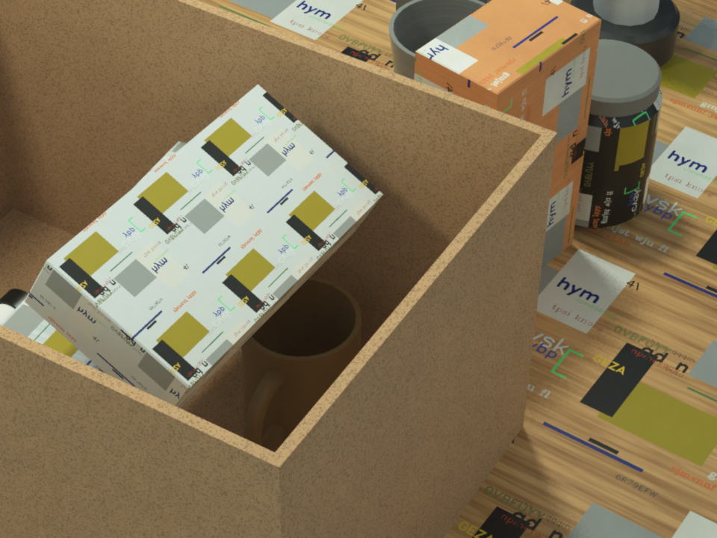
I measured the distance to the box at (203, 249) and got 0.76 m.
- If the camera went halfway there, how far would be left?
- That comes to 0.38 m.
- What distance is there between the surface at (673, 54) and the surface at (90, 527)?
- 0.579 m
